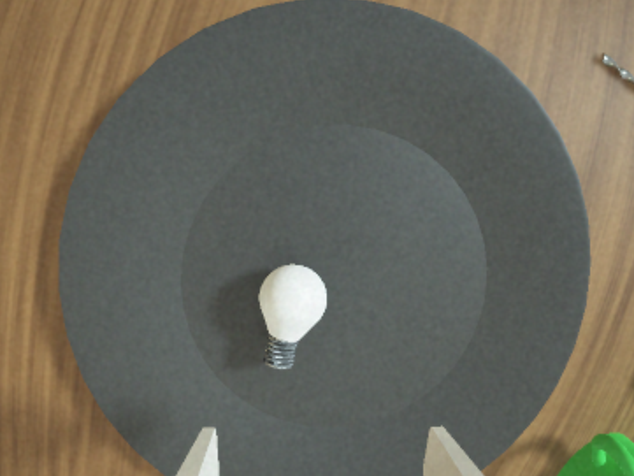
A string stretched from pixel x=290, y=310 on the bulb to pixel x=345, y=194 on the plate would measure 6 centimetres.
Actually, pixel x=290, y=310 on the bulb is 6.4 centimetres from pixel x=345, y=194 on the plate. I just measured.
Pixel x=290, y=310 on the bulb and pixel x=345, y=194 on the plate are 6.4 centimetres apart.
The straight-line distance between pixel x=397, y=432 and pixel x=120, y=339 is 16 centimetres.
